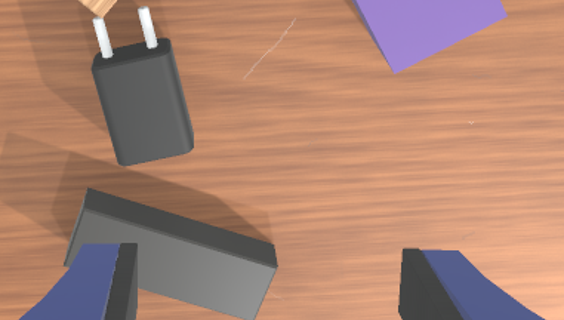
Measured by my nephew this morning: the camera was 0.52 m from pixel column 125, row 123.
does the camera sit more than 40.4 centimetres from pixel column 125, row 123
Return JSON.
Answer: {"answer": true}
